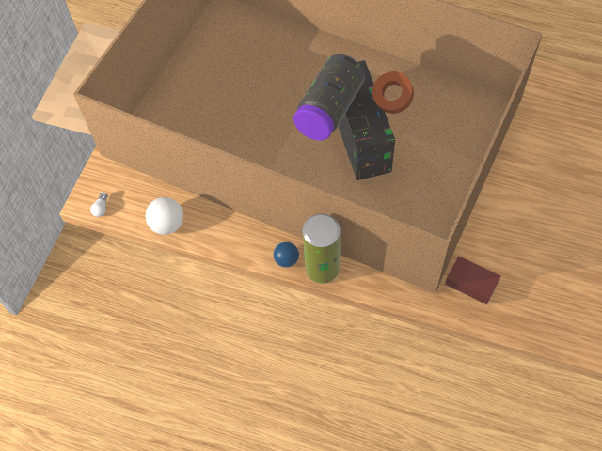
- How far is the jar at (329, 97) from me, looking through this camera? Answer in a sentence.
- The jar at (329, 97) has a depth from the camera of 124 centimetres.
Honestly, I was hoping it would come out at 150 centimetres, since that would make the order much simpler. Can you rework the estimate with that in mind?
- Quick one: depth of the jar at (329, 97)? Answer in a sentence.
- In camera coordinates, the jar at (329, 97) has a depth of 124 centimetres.
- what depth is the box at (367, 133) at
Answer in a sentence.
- Relative to the camera, the box at (367, 133) sits at a depth of 129.7 centimetres.
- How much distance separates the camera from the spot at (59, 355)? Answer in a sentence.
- The spot at (59, 355) is at a depth of 194.8 centimetres.
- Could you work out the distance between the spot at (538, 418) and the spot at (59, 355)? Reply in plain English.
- Straight-line distance, the spot at (538, 418) to the spot at (59, 355): 109.1 centimetres.
